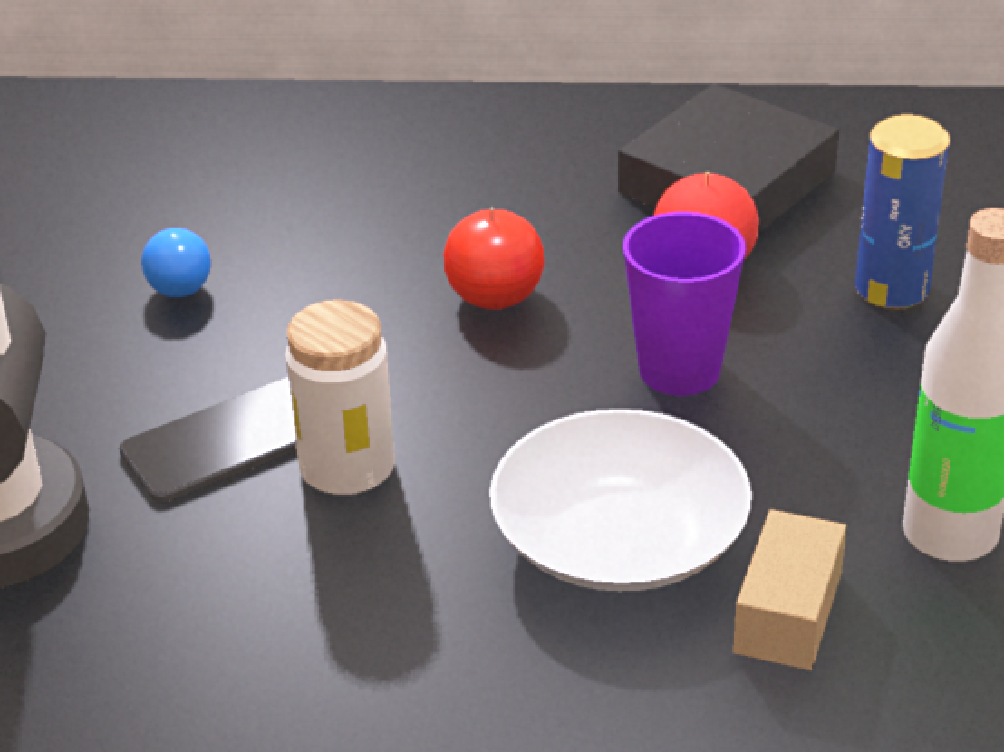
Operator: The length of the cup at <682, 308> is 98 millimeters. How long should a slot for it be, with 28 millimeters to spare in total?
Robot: 126 millimeters
